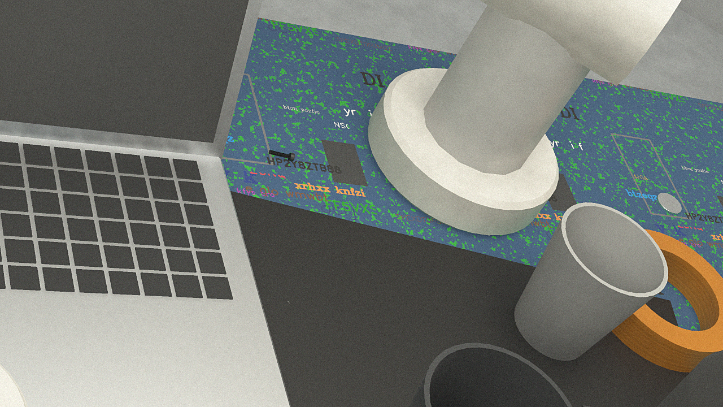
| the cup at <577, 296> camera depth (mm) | 831 |
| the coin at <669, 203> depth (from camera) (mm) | 1061 |
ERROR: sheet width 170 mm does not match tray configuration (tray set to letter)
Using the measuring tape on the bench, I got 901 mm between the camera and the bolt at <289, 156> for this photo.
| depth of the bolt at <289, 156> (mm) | 901 |
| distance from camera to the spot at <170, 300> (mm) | 756 |
